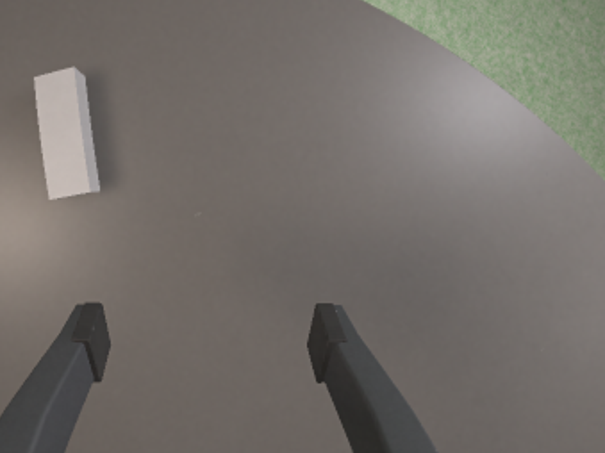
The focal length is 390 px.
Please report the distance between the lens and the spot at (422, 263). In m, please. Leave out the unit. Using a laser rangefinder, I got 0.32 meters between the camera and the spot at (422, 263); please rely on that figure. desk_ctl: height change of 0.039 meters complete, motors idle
0.32
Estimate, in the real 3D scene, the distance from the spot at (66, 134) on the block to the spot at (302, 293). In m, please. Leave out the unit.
0.203
